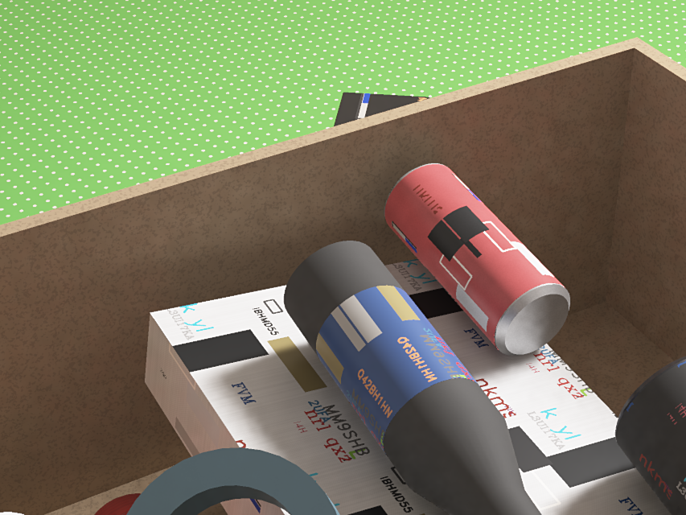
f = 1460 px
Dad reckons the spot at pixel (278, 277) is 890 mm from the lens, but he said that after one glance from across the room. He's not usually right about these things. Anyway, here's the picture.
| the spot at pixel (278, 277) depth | 937 mm |
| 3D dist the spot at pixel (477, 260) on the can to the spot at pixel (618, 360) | 248 mm |
